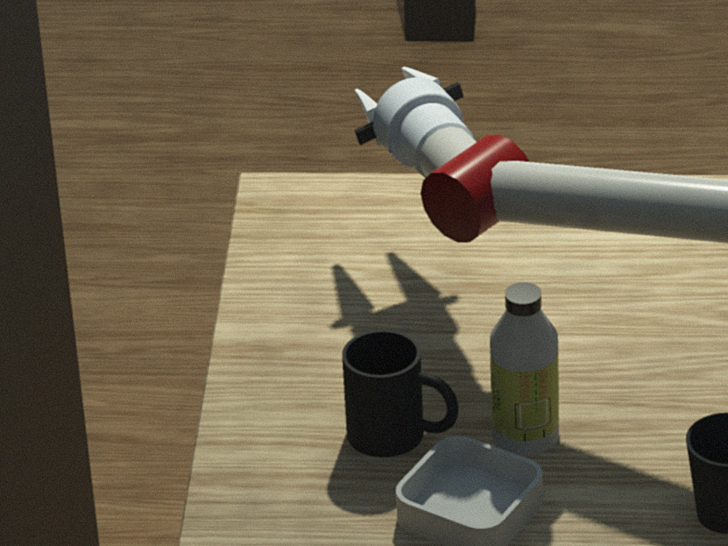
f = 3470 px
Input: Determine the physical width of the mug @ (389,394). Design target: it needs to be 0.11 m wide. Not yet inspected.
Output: 0.09 m
